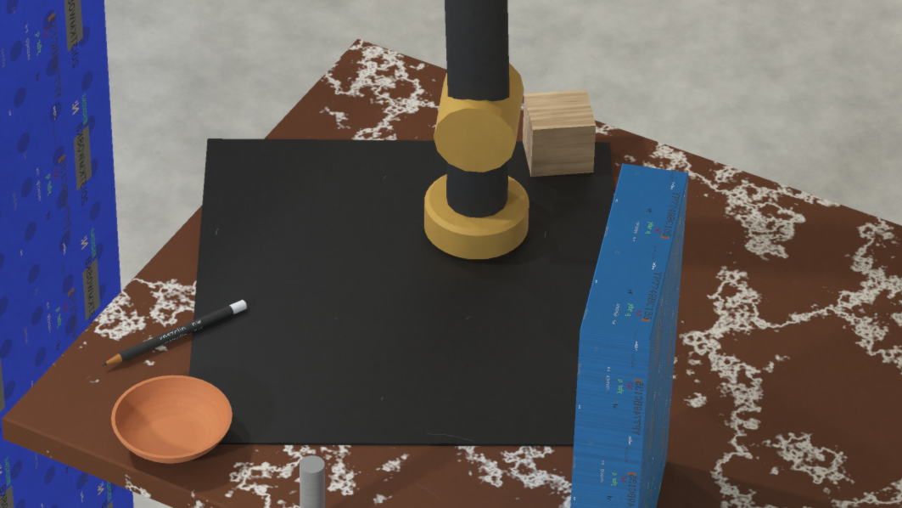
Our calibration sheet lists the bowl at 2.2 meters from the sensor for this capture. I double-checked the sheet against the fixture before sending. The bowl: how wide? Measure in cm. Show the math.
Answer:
Depth = 220.0 cm, as given
Edge pixels: (111, 419), (231, 419)
Span in pixels = 231 - 111 = 120 px
Focal length ~ 3440 px
Real span = depth * span in pixels / focal length = 220.0 * 120 / 3440 = 7.7 cm
